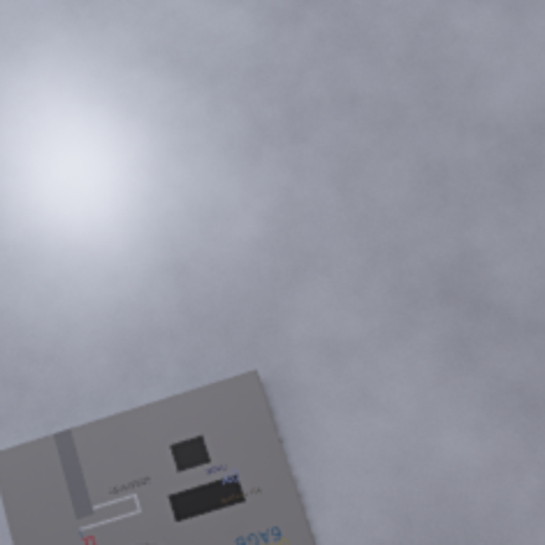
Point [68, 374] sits 35 cm from the camera.
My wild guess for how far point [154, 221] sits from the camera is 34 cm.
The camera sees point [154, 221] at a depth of 37 cm.
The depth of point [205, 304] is 36 cm.
